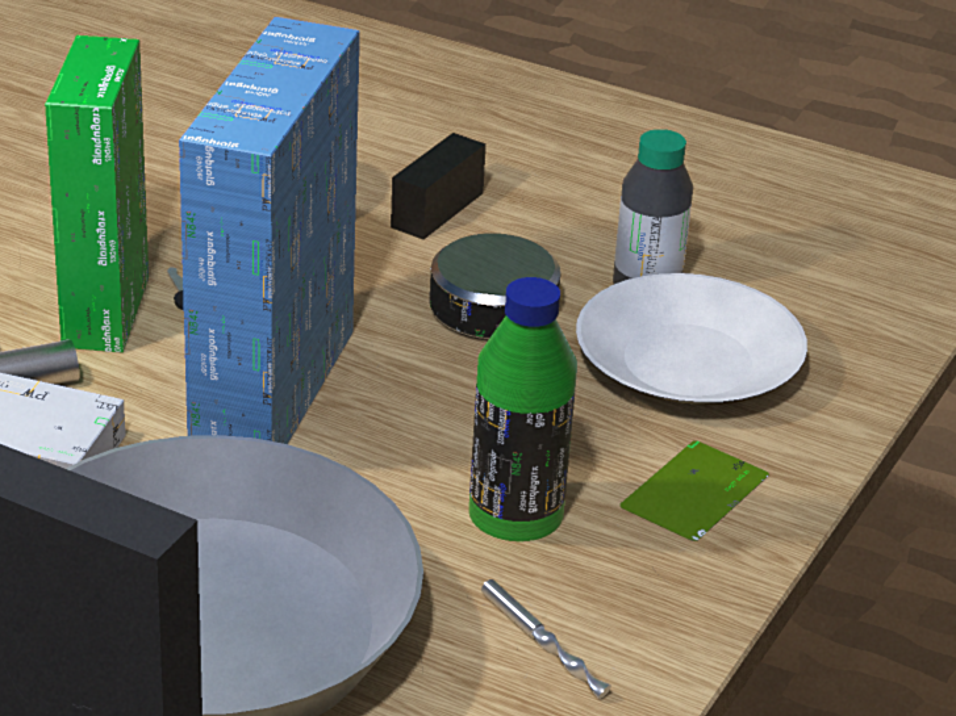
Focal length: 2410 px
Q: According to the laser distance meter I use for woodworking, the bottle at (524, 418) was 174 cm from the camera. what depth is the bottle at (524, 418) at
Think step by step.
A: Distance from the camera ≈ 174.0 cm, as given
So the depth is 174.0 cm.
